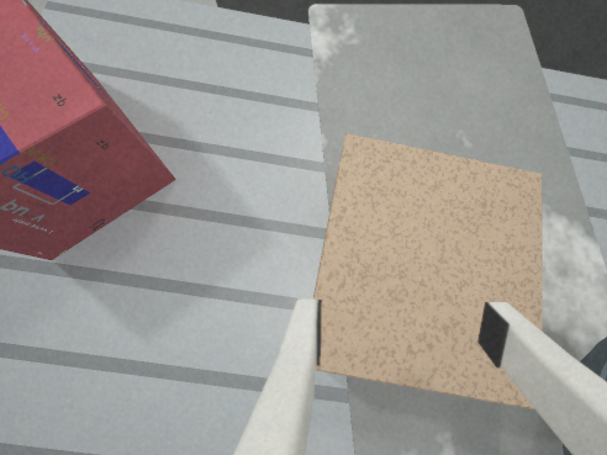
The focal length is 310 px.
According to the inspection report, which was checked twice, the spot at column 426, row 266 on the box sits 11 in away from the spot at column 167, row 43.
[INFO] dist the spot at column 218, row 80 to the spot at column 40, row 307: 8.2 in
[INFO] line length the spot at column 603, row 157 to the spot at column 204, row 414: 14.8 in
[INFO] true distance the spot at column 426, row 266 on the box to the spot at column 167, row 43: 11 in
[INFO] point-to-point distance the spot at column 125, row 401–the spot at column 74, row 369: 1.5 in
